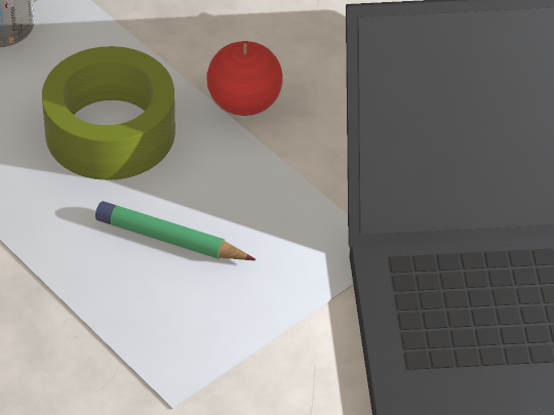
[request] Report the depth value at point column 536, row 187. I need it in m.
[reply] 1.63 metres
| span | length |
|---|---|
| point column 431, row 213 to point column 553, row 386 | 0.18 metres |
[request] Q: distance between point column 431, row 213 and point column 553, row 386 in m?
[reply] 0.18 metres
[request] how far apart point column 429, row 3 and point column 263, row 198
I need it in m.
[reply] 0.23 metres
